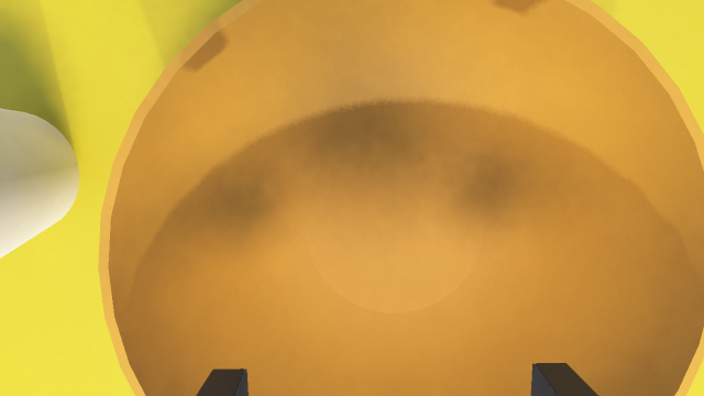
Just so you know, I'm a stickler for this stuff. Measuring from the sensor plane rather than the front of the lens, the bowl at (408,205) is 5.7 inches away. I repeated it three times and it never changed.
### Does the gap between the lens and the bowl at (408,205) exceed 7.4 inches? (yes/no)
no

